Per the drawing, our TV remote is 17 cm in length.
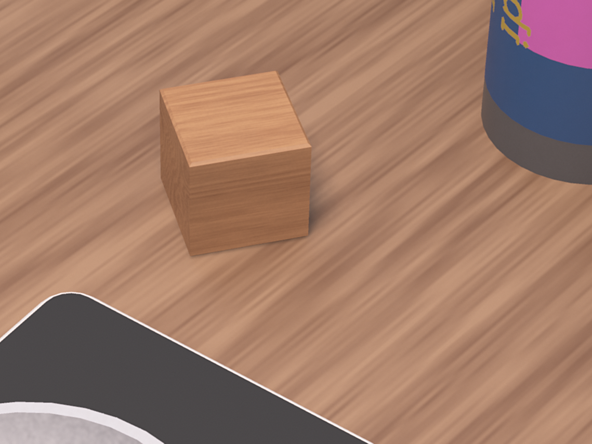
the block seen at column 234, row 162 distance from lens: 66.4 cm
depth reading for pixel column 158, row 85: 74.1 cm
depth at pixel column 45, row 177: 70.8 cm
